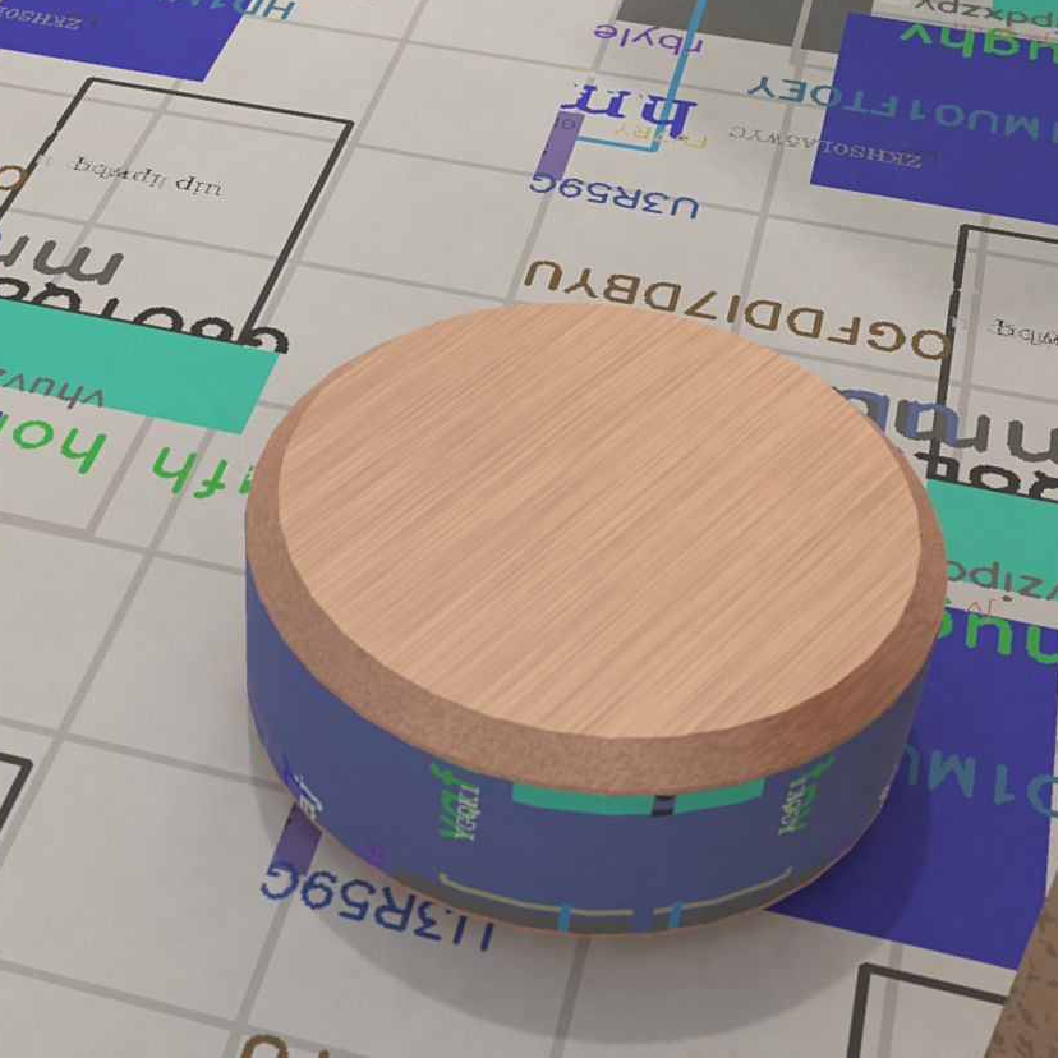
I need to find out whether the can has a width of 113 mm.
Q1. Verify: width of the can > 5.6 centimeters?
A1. yep

